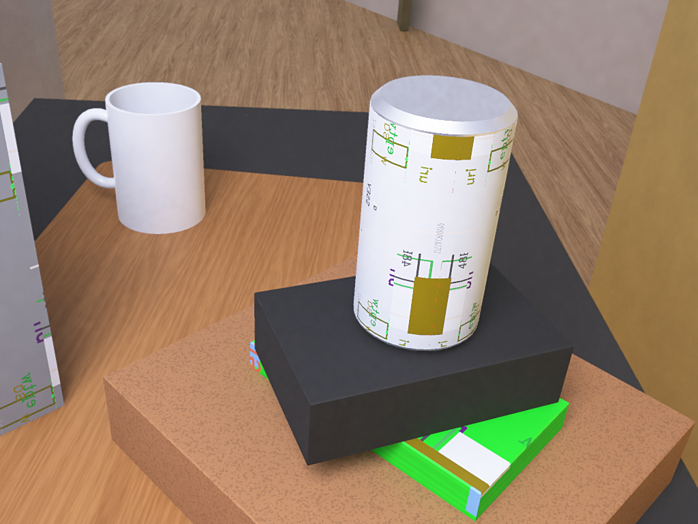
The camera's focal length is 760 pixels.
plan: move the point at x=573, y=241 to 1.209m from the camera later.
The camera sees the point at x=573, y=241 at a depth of 1.974m.
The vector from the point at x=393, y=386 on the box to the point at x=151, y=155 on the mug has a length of 0.367m.
